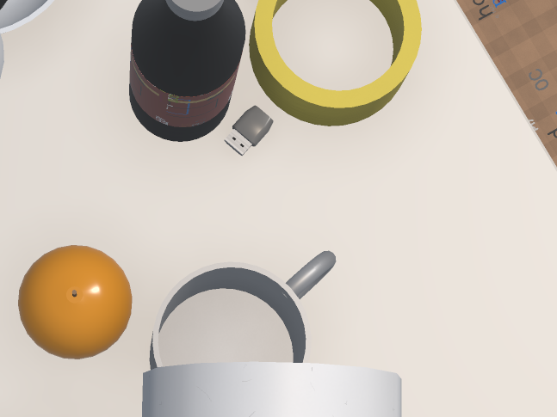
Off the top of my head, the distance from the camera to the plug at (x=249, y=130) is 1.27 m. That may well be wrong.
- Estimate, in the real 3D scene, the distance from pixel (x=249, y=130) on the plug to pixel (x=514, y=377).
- Approximately 0.21 m.
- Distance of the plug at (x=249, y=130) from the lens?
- 1.26 m.
